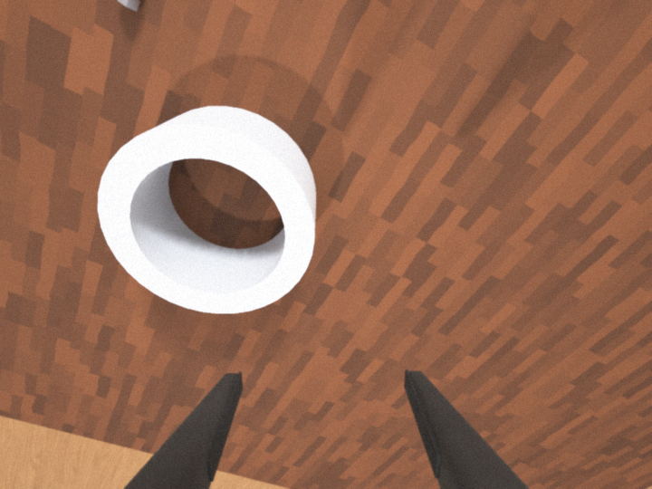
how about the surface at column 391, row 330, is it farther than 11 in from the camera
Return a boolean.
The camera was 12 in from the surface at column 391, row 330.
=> true
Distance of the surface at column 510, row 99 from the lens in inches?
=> 8.2
